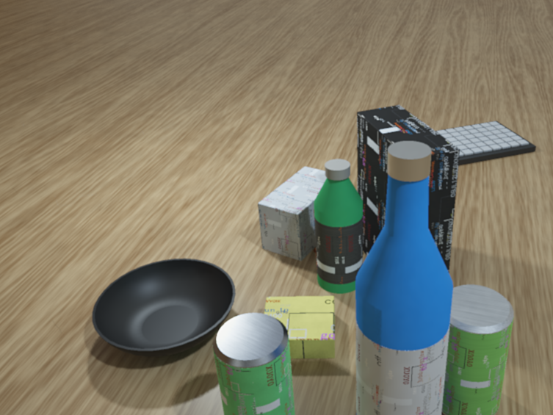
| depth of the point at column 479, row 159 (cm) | 101.5 |
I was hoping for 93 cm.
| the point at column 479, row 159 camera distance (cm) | 101.5 |
